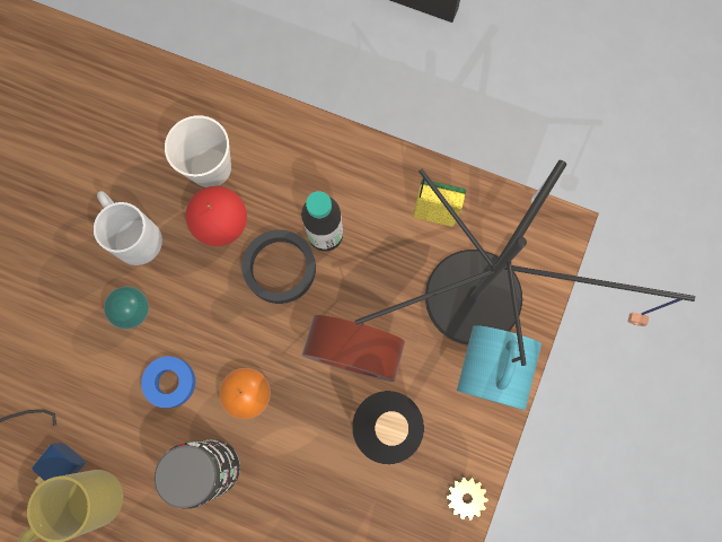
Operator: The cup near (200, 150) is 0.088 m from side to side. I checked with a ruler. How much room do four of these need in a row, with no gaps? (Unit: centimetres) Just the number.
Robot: 35.2
